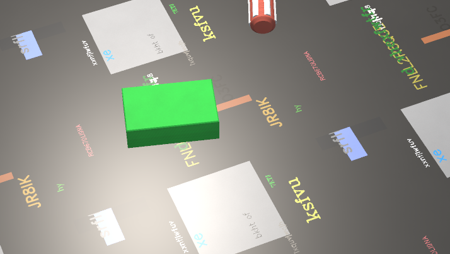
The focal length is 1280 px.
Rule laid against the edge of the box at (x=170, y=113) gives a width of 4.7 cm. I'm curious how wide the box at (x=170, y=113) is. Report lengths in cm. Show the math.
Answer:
Physical size ≈ 4.7 cm (from the question)
No estimate is needed, so the answer is 4.7 cm.
